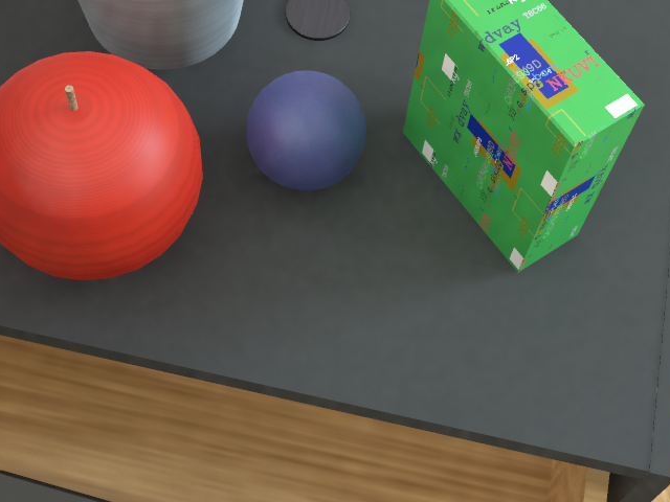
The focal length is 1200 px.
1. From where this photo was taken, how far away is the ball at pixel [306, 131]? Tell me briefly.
I'd estimate 403 mm.
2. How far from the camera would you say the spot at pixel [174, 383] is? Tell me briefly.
The depth is 506 mm.
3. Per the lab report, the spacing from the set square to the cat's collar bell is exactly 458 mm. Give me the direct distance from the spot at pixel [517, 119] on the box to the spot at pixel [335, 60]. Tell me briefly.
Estimated: 114 mm.
